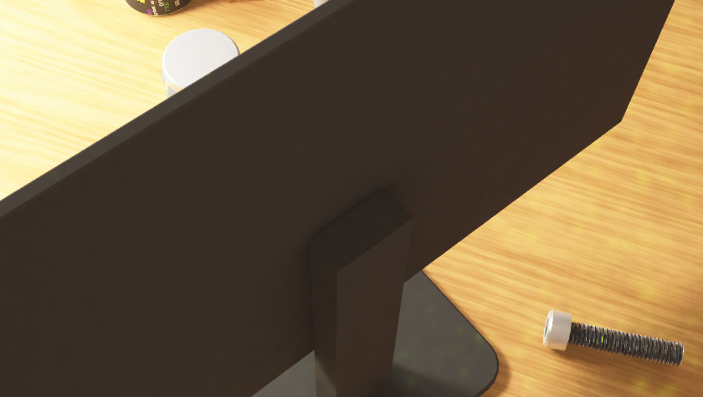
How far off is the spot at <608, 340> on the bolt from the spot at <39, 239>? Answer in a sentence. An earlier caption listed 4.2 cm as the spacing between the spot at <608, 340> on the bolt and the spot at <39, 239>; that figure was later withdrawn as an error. It comes to 54.3 cm.
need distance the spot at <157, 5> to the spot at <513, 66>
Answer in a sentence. It comes to 49.7 cm.
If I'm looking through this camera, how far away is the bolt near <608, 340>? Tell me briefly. 81.7 cm.
